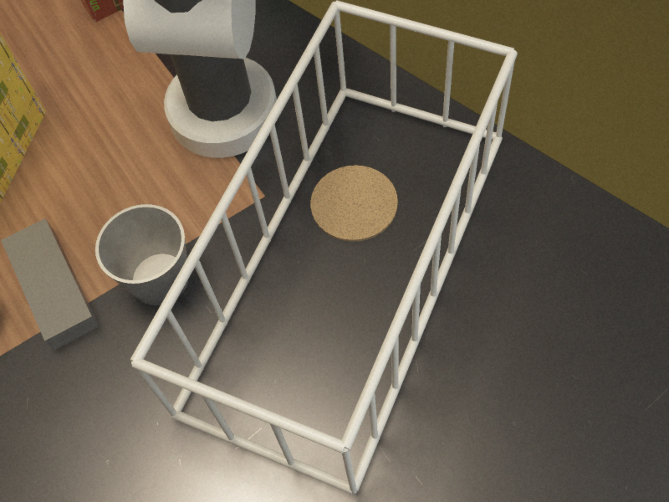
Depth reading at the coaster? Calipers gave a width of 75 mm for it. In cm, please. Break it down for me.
Real size = 7.5 cm (as stated)
Endpoints: (311, 203), (397, 203)
Size in the image = 397 − 311 = 86 px
Focal length ≈ 850 px
Depth = focal length × real size / size in the image = 850 × 7.5 / 86 = 74.1 cm
